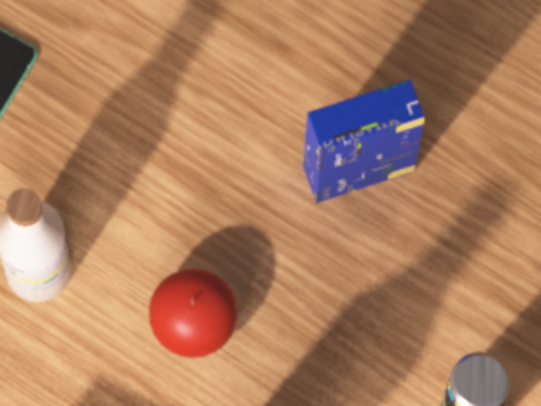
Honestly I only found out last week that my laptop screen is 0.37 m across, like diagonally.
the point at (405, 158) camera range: 3.07 m
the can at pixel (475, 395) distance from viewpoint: 2.93 m
